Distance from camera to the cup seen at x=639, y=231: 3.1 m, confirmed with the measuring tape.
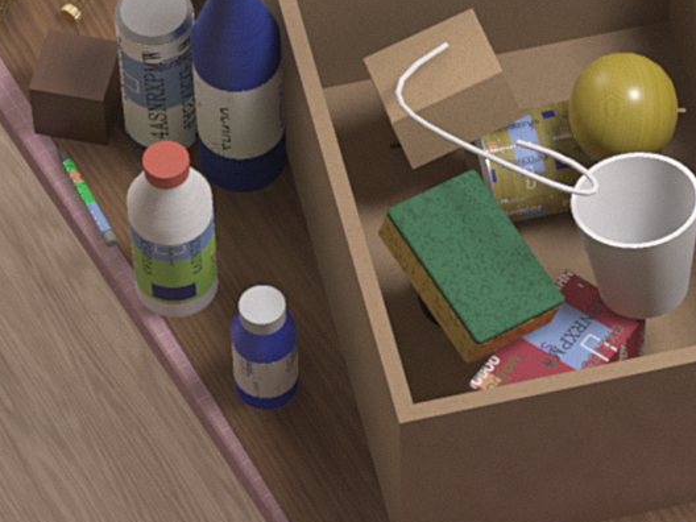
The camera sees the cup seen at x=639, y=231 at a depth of 3.1 m.
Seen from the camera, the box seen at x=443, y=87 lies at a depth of 3.14 m.
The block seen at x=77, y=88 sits 3.24 m from the camera.
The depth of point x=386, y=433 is 3 m.
